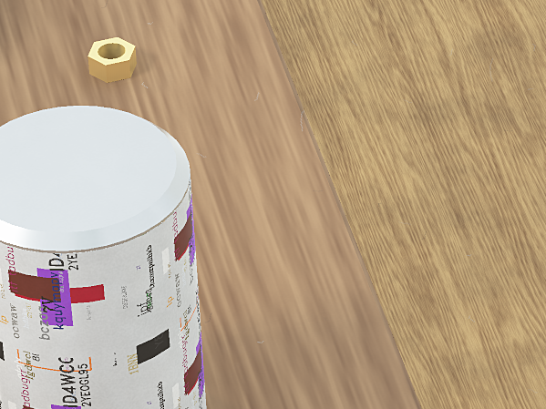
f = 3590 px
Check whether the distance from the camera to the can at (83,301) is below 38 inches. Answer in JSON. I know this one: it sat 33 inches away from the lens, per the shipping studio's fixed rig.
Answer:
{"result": true}
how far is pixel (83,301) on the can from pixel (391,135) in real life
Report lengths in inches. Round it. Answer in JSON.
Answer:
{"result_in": 52}
